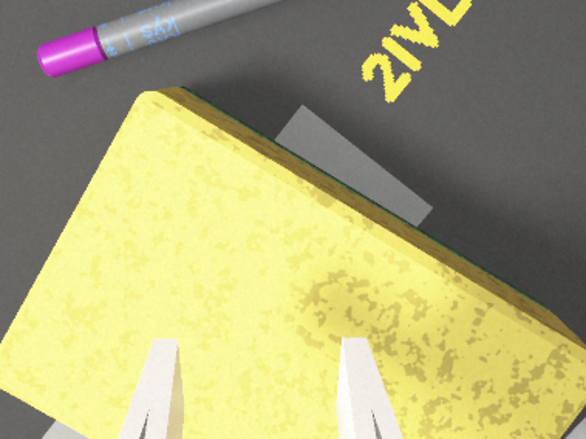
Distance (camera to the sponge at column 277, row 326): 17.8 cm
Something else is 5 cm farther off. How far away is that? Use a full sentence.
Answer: That comes to 22.8 cm.
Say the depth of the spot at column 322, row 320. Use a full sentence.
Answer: The distance from the camera to the spot at column 322, row 320 is 17.8 cm.
